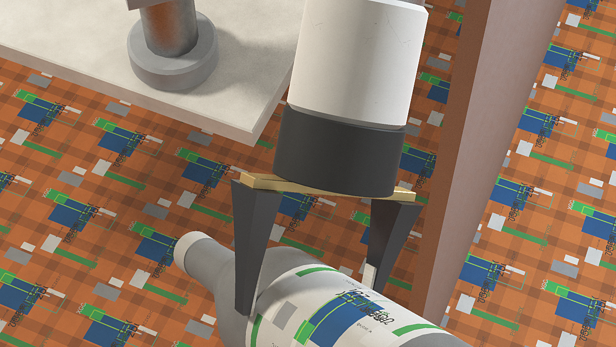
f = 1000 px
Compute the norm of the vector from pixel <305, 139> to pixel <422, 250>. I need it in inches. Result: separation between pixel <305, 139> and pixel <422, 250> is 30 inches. 30 inches
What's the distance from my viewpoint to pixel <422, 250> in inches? 54.5 inches
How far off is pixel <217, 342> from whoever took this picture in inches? 82.3 inches
